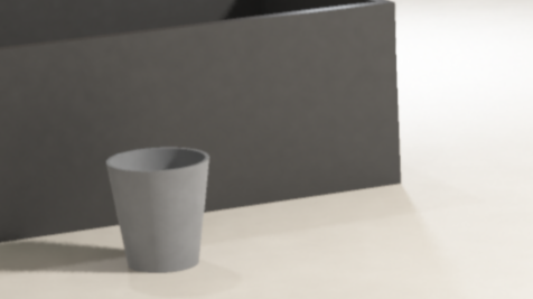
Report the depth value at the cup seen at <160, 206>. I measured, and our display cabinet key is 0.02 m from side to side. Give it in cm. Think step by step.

Actual span: about 7.1 cm
Opposite edges: (117, 210), (203, 210)
Span in pixels = 203 - 117 = 86 px
Focal length: about 2390 px
Depth = focal length * actual span / span in pixels = 2390 * 7.1 / 86 = 197.3 cm
